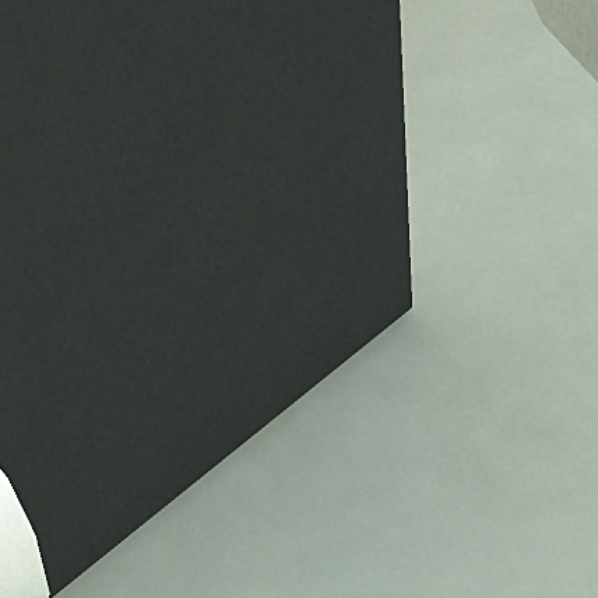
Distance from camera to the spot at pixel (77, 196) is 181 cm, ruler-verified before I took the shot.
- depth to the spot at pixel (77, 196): 181 cm
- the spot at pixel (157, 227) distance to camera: 187 cm
